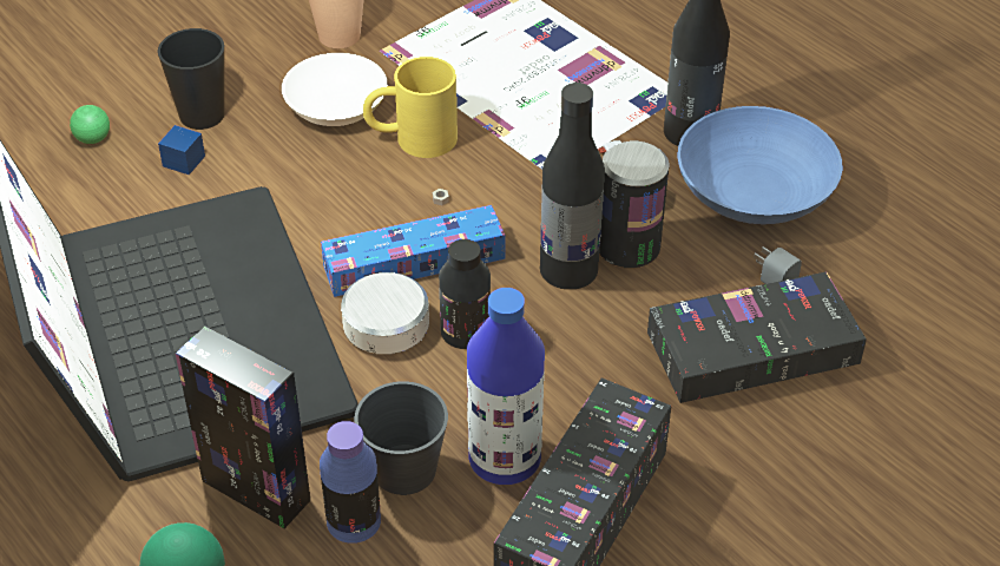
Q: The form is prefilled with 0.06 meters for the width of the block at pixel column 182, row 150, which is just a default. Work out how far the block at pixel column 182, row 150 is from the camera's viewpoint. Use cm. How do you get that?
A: Physical size ≈ 5.1 cm
Endpoints: (158, 142), (203, 156)
Size in the image = √((203 - 158)² + (156 - 142)²) = 47 px
Focal length ≈ 1620 px
Distance = focal length × physical size / size in the image = 1620 × 5.1 / 47 = 175.8 cm
